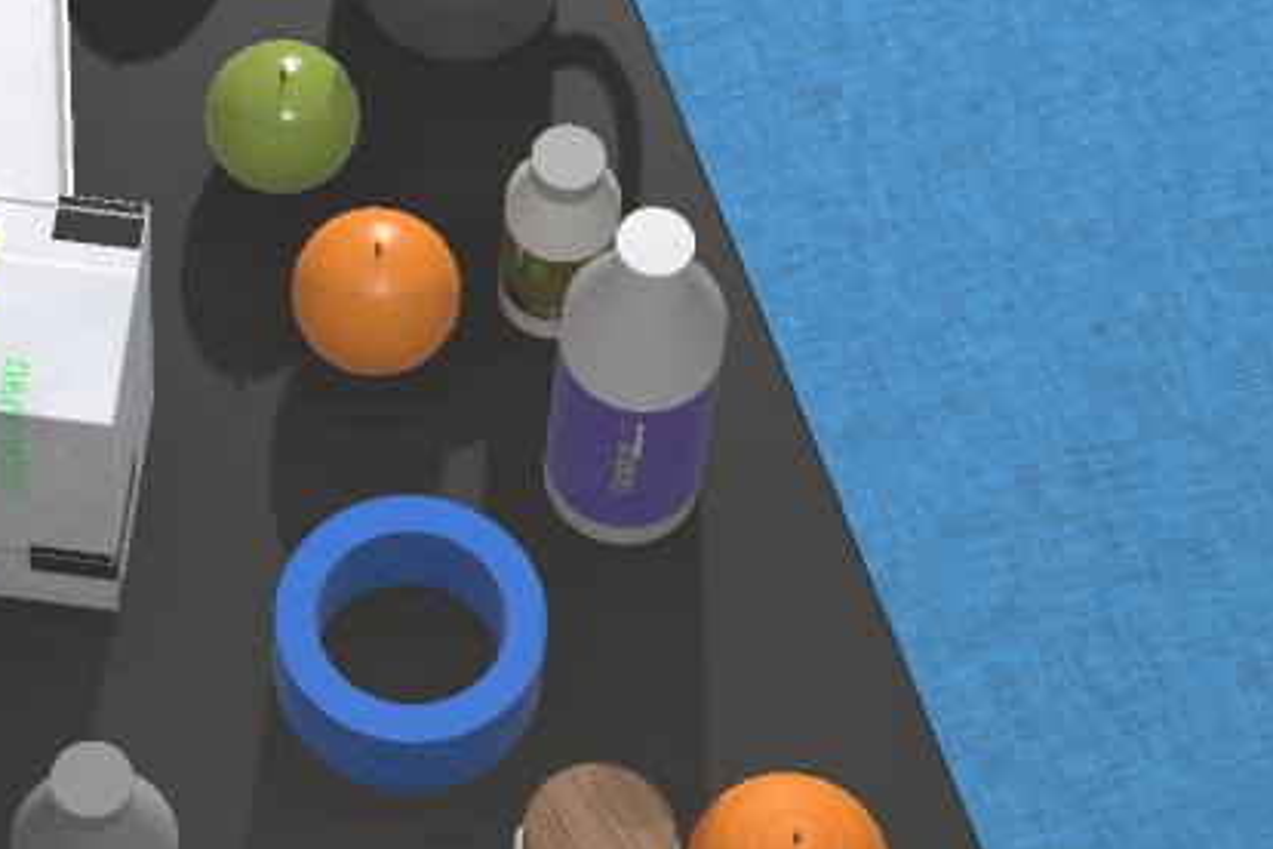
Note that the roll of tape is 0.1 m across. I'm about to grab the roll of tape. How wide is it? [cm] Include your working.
Physical size = 10.0 cm (your figure)
Answer: 10.0 cm
